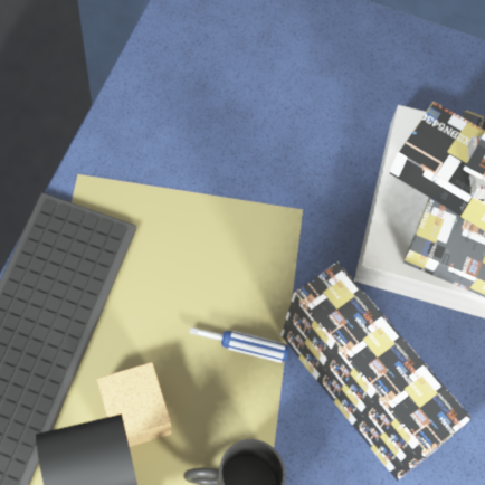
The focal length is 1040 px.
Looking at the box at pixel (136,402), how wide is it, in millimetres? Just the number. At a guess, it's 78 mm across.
64
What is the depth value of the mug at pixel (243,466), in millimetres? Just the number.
1157
